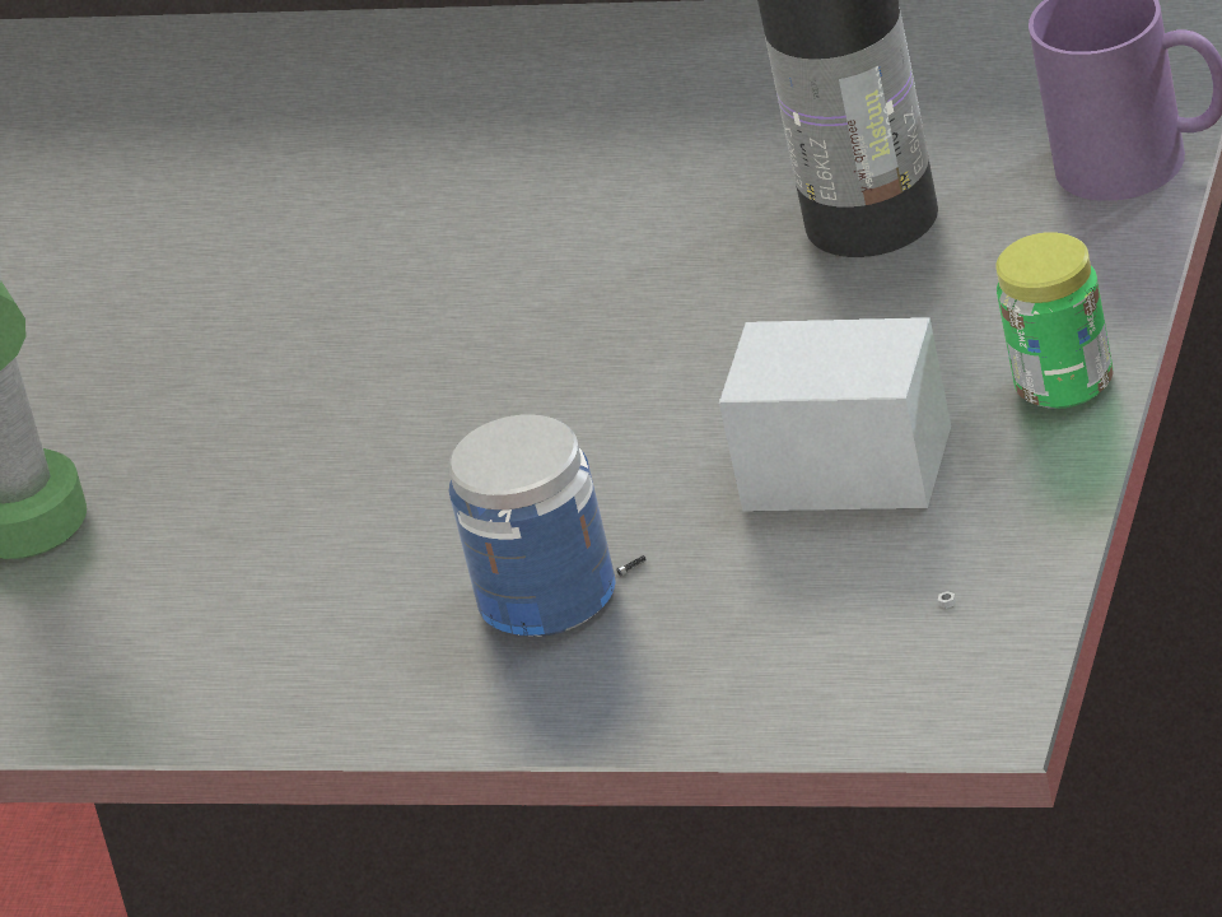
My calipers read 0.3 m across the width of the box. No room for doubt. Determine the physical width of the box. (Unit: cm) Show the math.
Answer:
Actual size = 30.0 cm (as stated)
No estimate is needed, so the answer is 30.0 cm.
